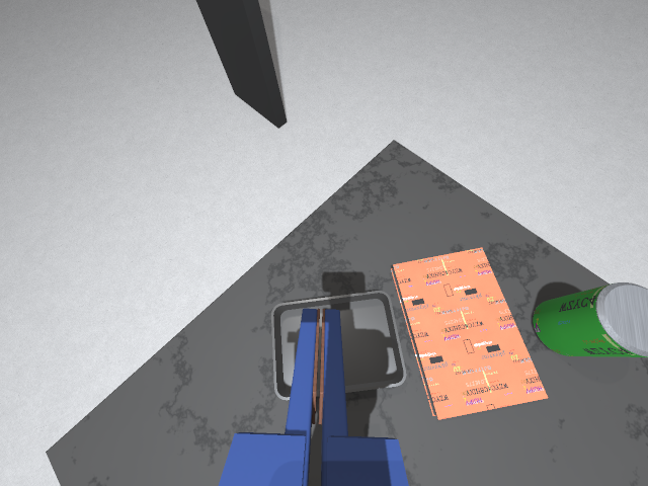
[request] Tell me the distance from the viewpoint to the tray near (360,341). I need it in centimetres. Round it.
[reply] 38 centimeters
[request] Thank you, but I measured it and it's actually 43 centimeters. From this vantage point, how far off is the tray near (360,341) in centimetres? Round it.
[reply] 43 centimeters
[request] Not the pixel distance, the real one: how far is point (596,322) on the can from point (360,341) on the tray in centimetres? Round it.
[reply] 29 centimeters
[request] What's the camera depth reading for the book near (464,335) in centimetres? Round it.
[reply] 41 centimeters
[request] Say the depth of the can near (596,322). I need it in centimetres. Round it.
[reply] 32 centimeters
